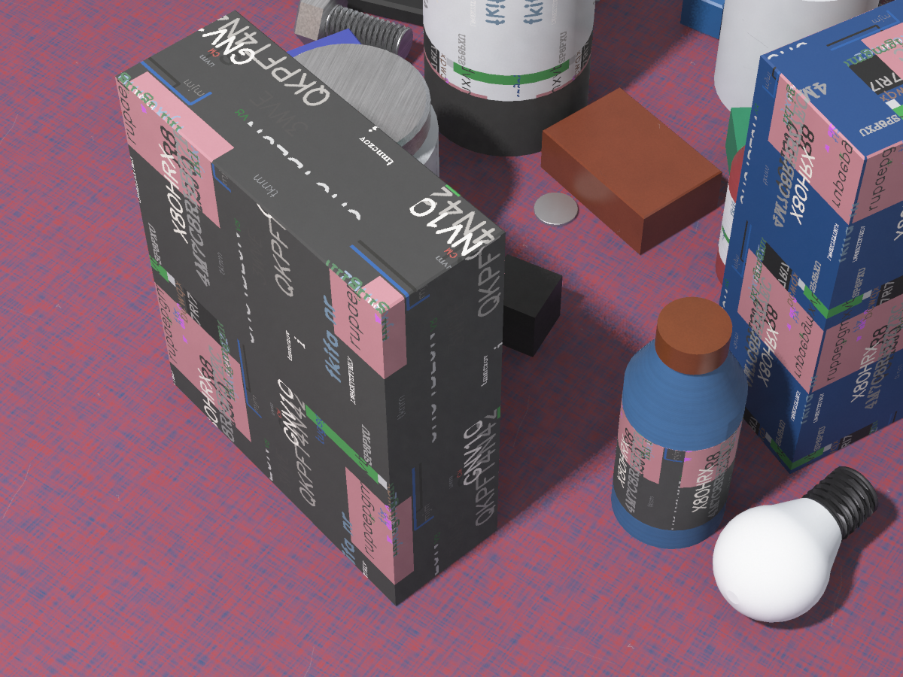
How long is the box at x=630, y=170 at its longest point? 0.084 meters
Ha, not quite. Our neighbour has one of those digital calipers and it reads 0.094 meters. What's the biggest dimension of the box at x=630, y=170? 0.094 meters
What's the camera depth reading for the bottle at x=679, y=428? 0.856 meters
